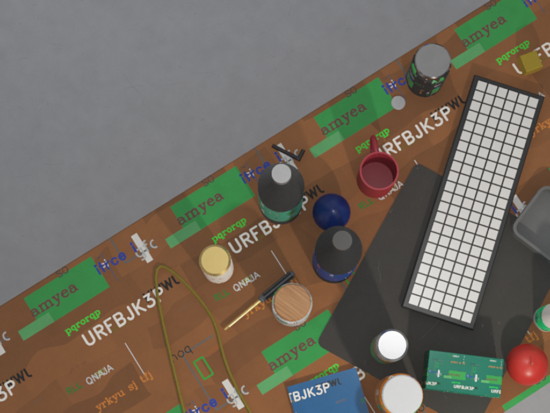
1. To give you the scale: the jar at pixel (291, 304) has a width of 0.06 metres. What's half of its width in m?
0.03 metres.
